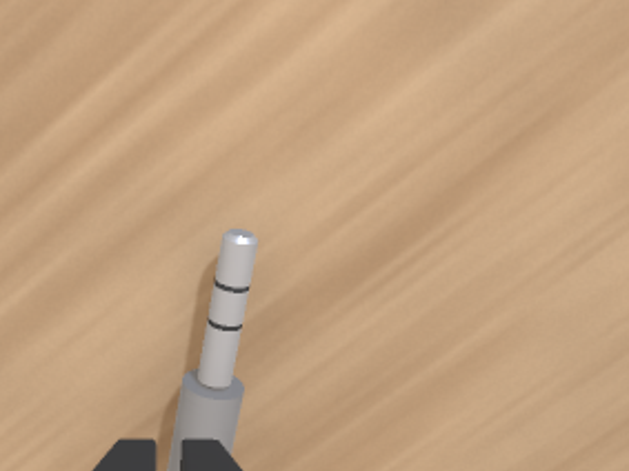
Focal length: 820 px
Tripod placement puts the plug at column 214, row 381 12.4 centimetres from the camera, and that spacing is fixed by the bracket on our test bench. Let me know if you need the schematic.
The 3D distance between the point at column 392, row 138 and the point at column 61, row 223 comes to 5.1 centimetres.
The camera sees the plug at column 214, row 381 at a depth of 12.4 centimetres.
